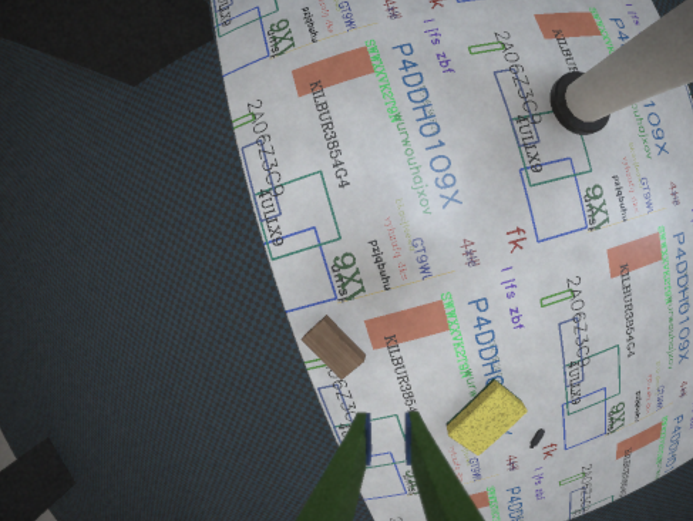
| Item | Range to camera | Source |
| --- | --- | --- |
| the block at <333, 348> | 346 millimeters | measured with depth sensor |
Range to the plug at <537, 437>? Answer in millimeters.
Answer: 338
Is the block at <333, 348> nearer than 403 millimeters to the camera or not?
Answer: Yes
